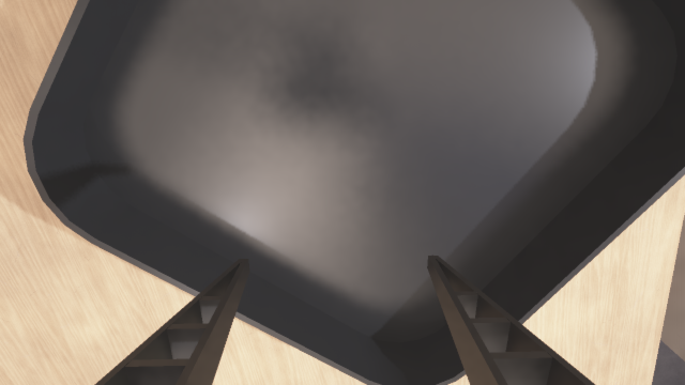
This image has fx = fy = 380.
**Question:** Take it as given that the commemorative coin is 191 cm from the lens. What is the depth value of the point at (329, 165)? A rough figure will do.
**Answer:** 23 cm

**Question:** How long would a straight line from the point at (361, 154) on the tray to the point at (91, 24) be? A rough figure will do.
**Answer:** 15 cm

